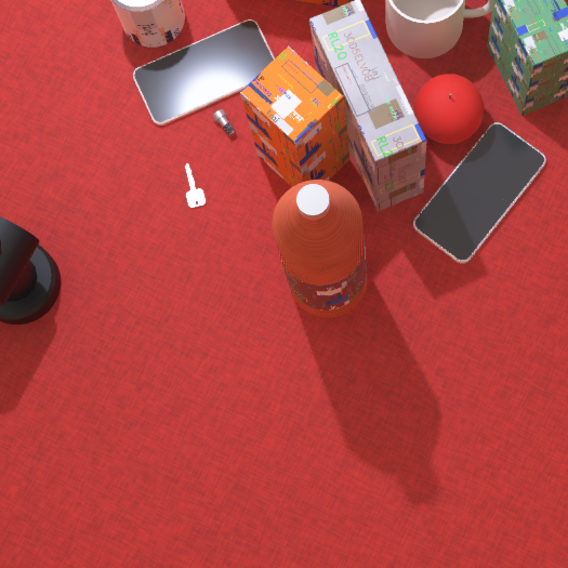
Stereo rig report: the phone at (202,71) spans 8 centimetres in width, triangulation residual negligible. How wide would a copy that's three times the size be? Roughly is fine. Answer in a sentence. That would be 24 centimetres.
